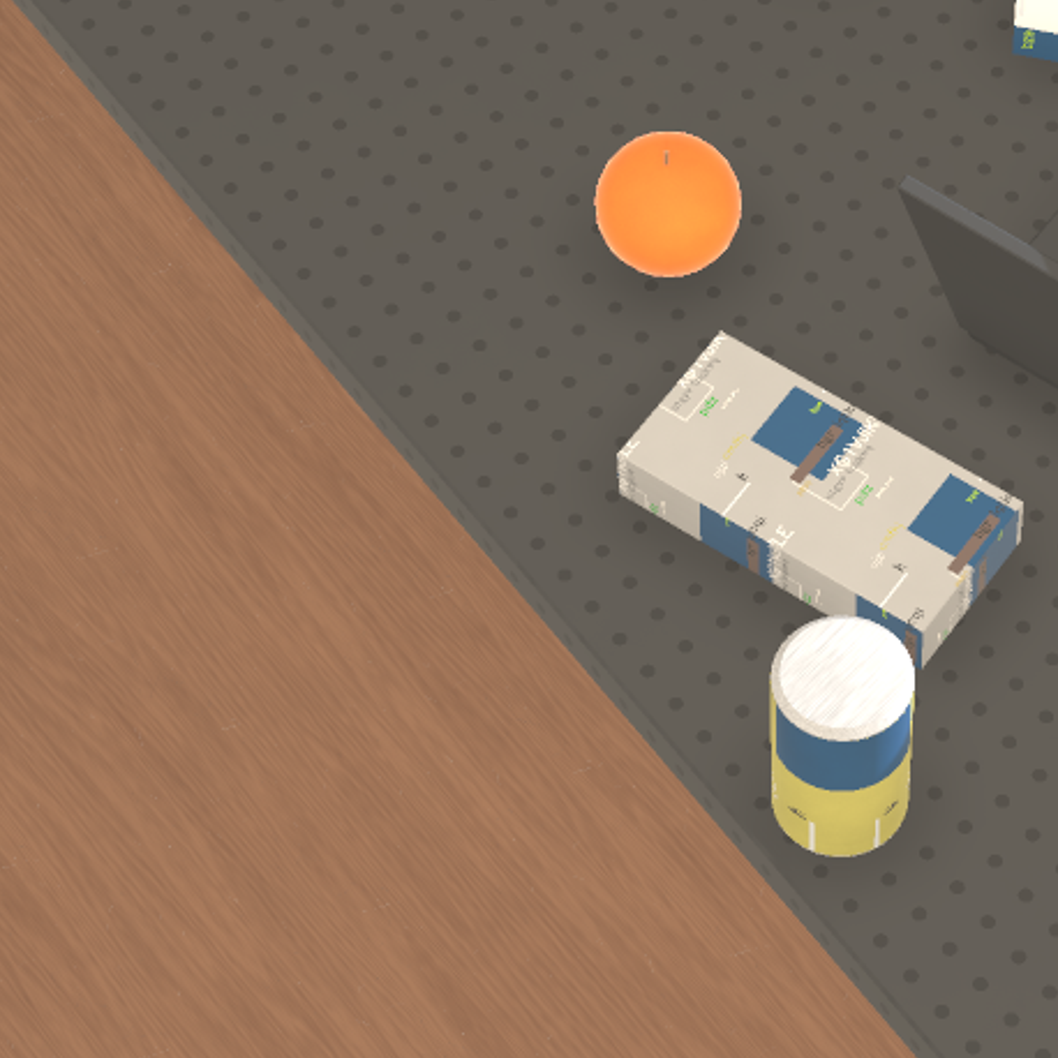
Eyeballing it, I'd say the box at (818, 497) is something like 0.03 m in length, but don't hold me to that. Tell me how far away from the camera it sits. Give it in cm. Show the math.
True span ~ 18.8 cm
Edges: (660, 404), (981, 591)
Apparent span = sqrt((981 - 660)**2 + (591 - 404)**2) = 371 px
Focal length ~ 4280 px
Depth = focal length * true span / apparent span = 4280 * 18.8 / 371 = 216.9 cm
